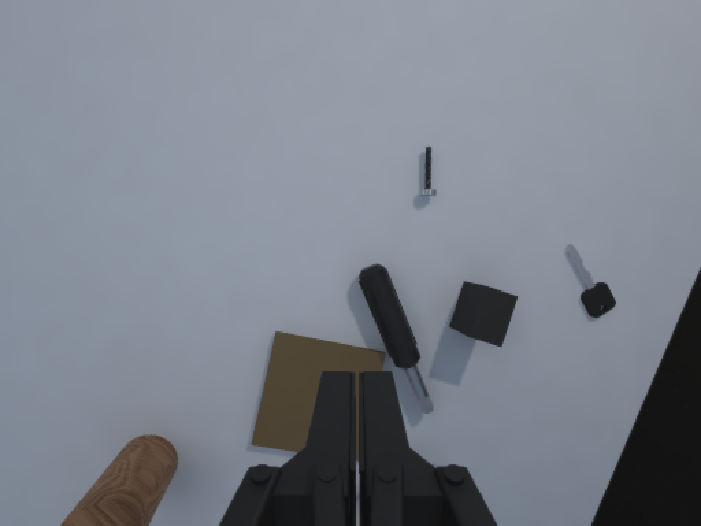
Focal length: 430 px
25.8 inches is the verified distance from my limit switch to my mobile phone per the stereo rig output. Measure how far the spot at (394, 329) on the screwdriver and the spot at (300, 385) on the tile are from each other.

2.6 inches

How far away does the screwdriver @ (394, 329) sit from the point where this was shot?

9.9 inches

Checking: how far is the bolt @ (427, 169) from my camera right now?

10.3 inches

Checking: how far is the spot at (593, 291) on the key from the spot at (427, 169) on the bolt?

5.4 inches

